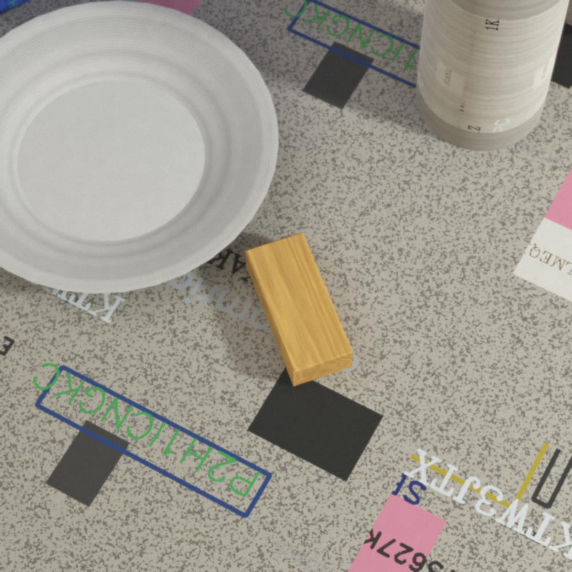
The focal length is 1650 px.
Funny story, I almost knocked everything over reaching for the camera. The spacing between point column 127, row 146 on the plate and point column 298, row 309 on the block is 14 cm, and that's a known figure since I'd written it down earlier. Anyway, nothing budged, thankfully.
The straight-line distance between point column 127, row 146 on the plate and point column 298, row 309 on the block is 14 cm.
